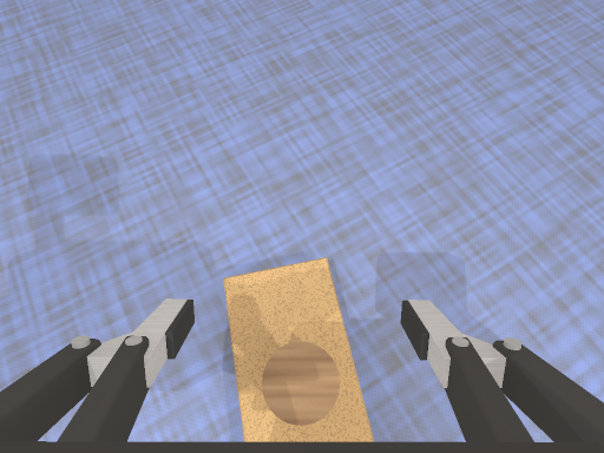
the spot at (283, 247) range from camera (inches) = 9.3
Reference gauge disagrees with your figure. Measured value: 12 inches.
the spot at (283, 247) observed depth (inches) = 12
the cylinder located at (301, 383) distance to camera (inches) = 7.5
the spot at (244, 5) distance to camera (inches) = 17
